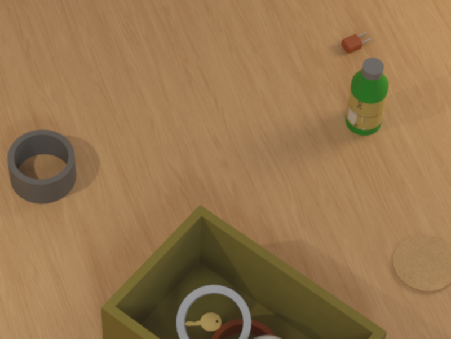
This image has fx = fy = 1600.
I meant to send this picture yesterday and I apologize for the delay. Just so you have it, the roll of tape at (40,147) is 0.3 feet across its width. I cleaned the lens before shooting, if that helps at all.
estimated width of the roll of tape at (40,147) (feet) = 0.3
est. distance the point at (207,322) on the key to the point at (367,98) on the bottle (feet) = 1.3
